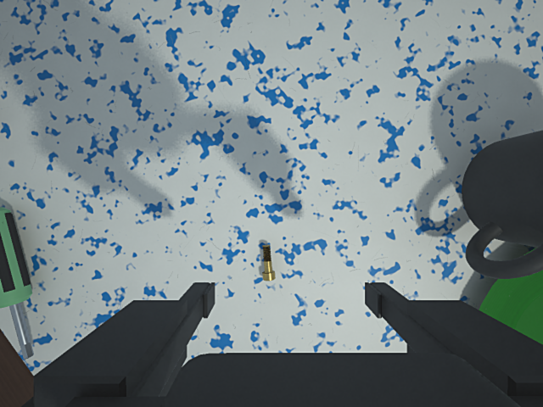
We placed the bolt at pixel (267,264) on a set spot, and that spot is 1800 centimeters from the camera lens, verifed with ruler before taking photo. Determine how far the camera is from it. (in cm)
That 1800 centimeters doesn't fit this picture. I'd estimate 22 centimeters.
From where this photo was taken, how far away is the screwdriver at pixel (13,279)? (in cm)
Approx. 20.9 centimeters.
